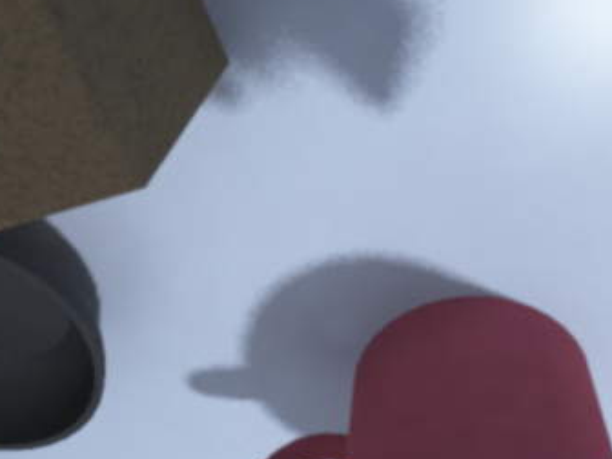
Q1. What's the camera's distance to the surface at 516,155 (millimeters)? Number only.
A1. 218

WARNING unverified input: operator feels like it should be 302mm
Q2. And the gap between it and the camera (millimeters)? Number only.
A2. 218

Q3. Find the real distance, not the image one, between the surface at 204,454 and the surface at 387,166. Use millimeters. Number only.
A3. 152

